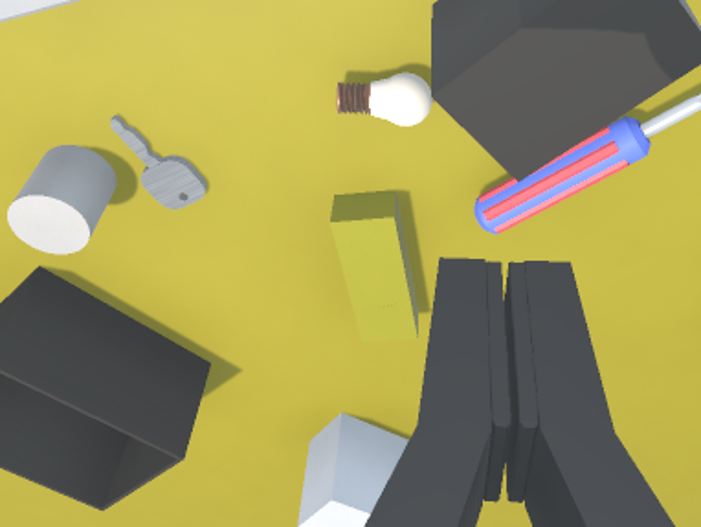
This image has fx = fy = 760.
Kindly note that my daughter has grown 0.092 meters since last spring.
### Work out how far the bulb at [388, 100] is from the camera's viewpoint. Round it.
0.27 meters

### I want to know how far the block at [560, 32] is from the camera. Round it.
0.2 meters

